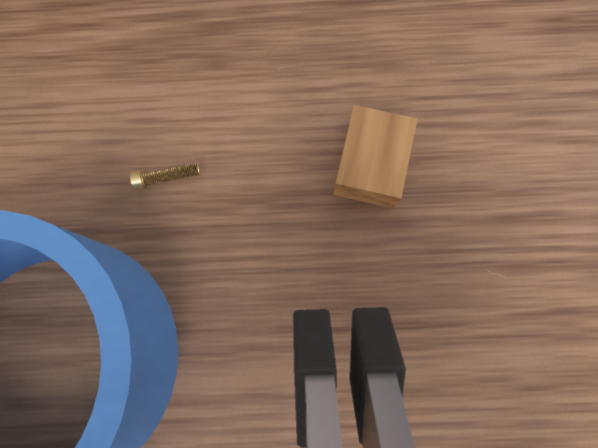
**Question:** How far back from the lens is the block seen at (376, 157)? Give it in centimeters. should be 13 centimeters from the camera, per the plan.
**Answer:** It's about 17.4 centimeters away.

